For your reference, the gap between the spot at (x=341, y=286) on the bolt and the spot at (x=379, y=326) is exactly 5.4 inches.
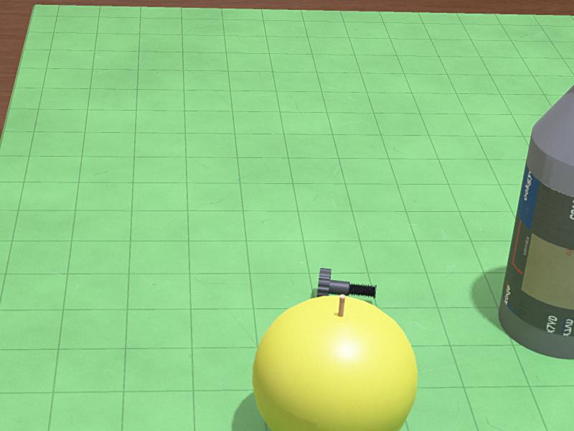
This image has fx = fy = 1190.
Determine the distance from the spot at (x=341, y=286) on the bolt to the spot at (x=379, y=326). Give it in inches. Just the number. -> 5.4
